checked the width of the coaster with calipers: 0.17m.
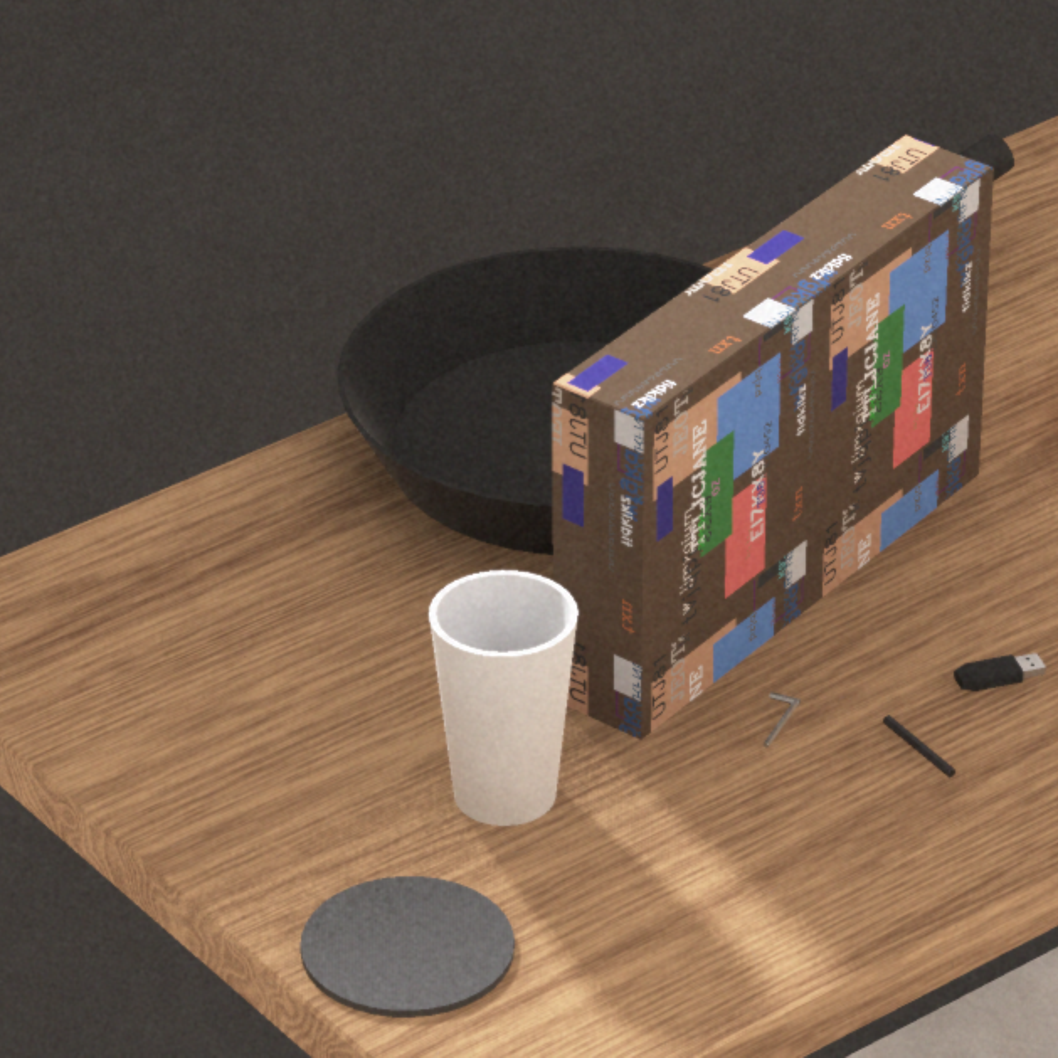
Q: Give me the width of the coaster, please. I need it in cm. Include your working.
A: True size ≈ 17.0 cm, as given
So the width is 17.0 cm.
